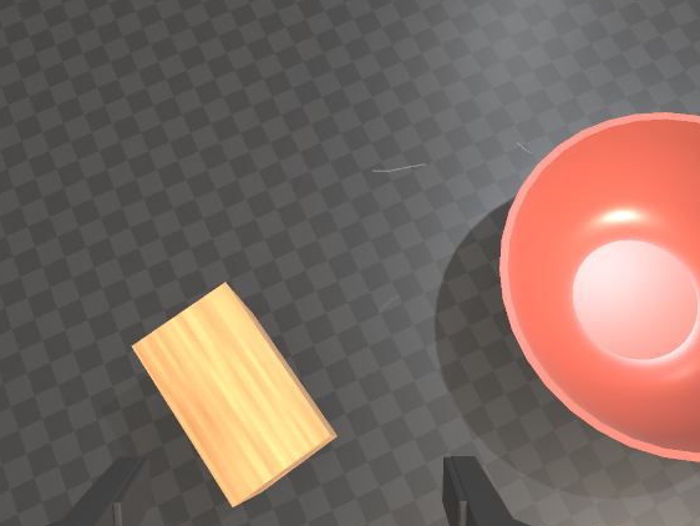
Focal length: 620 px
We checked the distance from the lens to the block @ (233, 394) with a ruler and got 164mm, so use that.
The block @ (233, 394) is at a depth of 164mm.
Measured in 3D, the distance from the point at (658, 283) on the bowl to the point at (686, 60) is 90mm.
